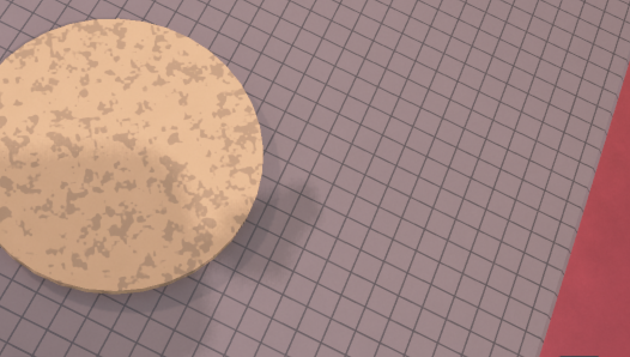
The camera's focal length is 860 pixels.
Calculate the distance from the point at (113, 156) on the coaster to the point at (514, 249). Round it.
14 cm.
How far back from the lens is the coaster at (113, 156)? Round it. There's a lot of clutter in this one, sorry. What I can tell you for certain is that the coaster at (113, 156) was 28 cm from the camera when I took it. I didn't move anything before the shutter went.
28 cm.
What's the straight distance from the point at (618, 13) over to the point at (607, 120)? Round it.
5 cm.
